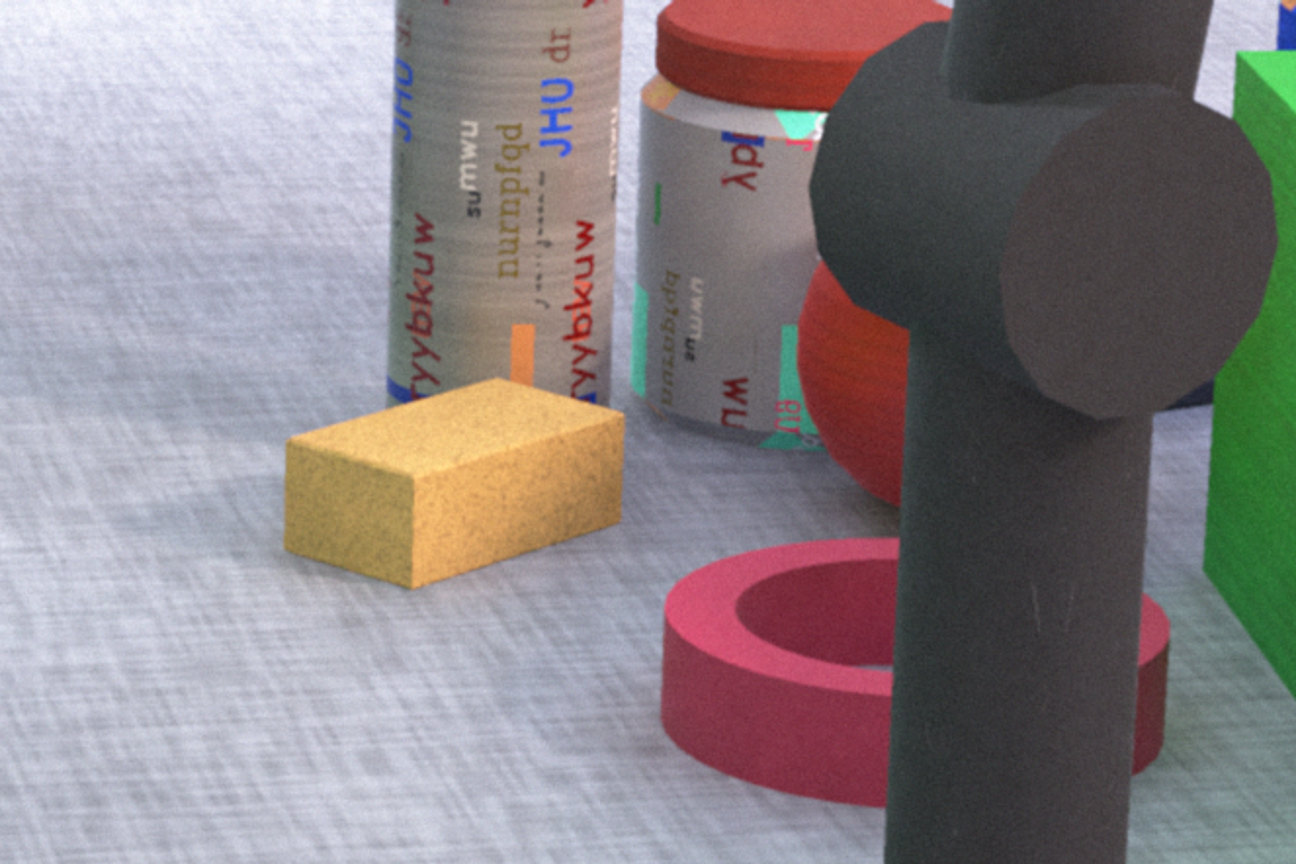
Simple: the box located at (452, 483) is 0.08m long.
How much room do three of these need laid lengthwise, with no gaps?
0.24m

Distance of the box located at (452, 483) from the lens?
1.37m

